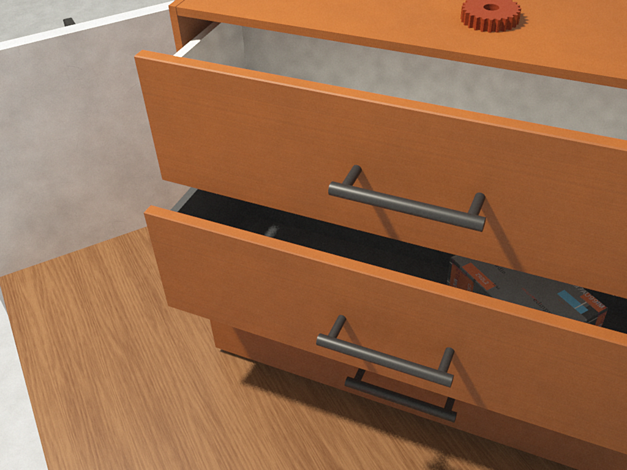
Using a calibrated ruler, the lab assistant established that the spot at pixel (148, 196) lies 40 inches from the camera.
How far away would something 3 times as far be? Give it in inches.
120 inches
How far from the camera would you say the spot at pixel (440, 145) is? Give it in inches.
19.8 inches
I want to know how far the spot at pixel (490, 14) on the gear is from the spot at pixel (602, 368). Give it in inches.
11.3 inches
